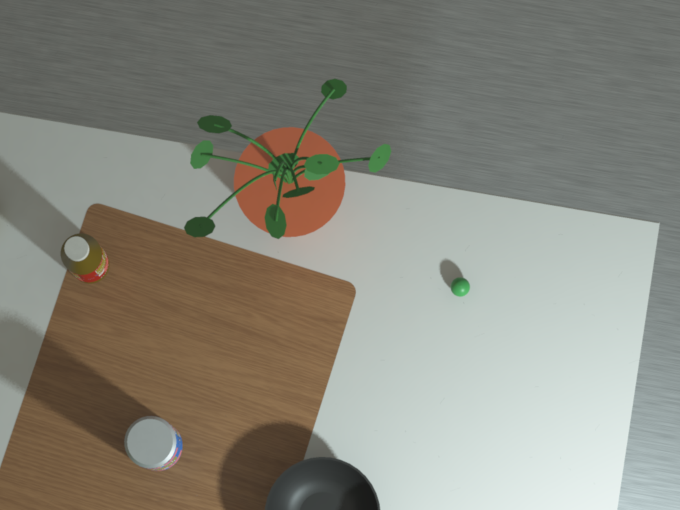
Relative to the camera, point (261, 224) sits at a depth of 247 cm.
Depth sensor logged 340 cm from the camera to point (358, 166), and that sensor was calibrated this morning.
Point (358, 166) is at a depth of 340 cm.
